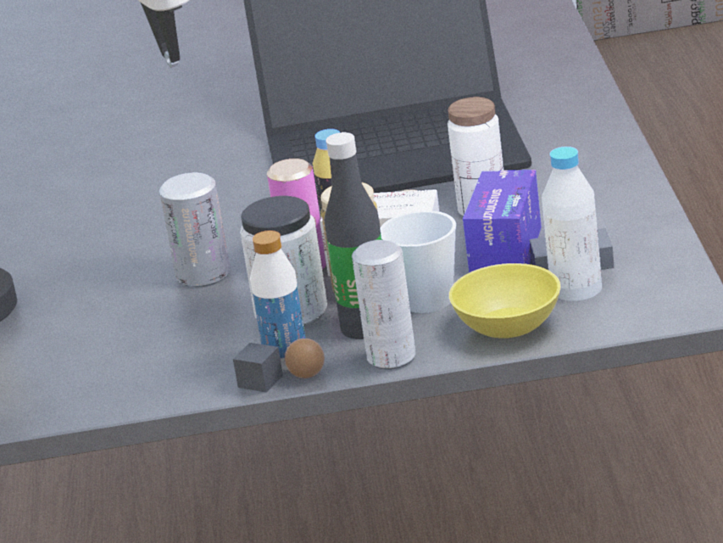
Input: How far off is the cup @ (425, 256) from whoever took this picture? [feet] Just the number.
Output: 7.9
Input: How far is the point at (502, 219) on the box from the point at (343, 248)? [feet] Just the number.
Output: 0.7
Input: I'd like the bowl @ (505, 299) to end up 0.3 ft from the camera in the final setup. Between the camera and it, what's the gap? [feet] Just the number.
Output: 7.9
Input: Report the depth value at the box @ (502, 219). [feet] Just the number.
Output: 8.1
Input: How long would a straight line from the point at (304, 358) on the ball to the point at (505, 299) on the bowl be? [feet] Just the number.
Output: 0.8
